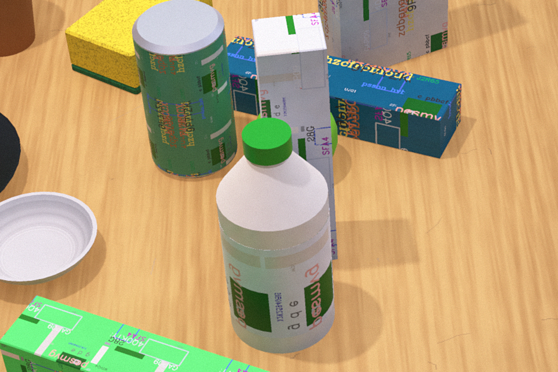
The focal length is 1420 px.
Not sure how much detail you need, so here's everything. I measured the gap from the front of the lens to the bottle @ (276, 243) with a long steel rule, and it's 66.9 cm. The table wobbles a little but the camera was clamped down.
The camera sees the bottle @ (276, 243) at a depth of 66.9 cm.
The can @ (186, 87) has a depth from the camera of 77.9 cm.
